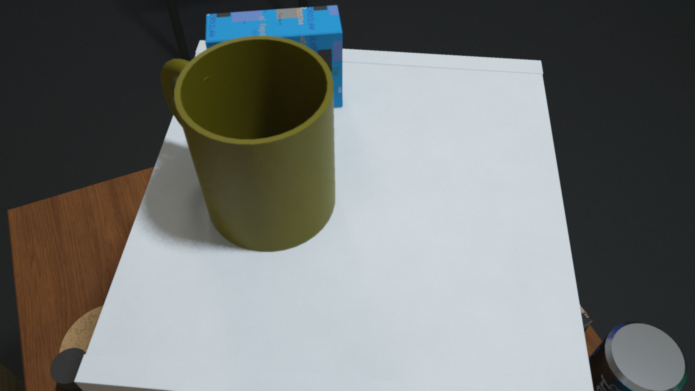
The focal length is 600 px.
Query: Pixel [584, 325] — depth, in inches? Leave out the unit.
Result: 24.2
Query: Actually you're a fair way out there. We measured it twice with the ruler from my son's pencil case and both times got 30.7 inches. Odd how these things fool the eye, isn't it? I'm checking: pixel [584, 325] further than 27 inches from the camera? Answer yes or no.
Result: Yes.
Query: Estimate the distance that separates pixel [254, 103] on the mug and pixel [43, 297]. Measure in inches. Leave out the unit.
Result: 22.2
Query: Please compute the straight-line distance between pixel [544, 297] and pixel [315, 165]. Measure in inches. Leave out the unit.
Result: 7.3
